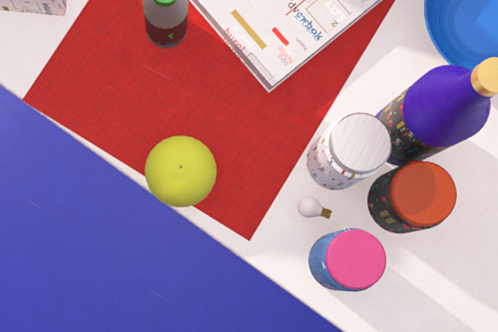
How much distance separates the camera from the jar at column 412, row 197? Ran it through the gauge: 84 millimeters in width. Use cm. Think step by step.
Actual span ≈ 8.4 cm (given)
Opposite edges: (396, 167), (427, 229)
Span in pixels = √((427 - 396)² + (229 - 167)²) = 69 px
Focal length ≈ 850 px
Distance = focal length × actual span / span in pixels = 850 × 8.4 / 69 = 103.5 cm
